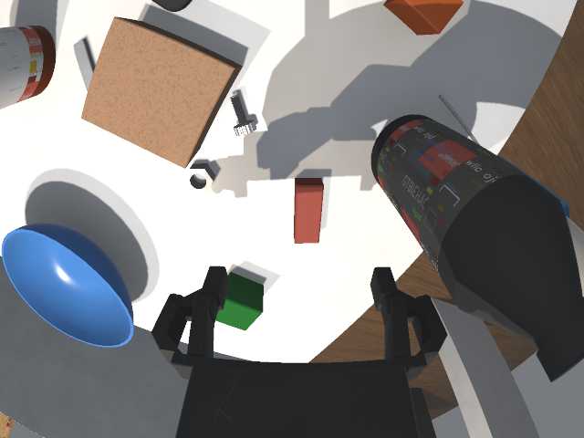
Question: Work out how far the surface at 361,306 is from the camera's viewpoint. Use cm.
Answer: About 28.6 centimetres from the camera.

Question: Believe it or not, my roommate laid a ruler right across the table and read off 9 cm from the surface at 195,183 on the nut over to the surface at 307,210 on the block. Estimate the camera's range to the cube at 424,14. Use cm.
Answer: That's 11.9 centimetres.

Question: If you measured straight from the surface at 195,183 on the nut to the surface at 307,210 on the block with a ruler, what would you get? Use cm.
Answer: Using the given value, 9 centimetres.

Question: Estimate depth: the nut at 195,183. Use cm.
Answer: 20.5 centimetres.

